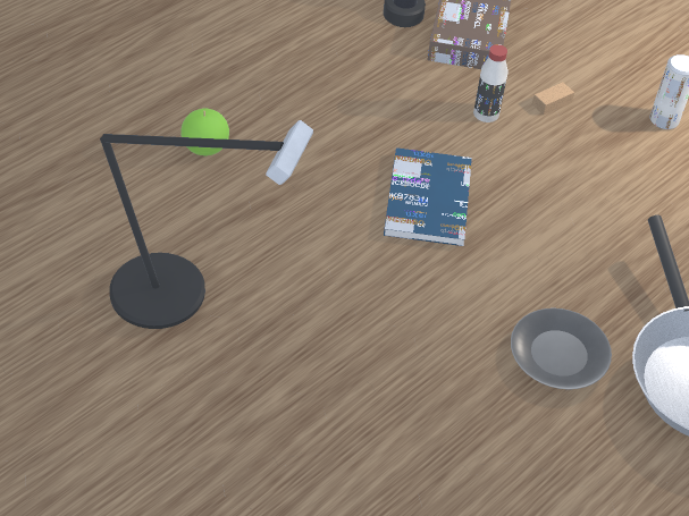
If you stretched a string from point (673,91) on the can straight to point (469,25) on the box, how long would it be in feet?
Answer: 1.3 ft
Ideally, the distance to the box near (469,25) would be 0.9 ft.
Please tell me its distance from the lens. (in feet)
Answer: 7.5 ft
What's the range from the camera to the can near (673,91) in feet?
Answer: 7 ft
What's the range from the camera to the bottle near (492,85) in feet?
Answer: 7 ft
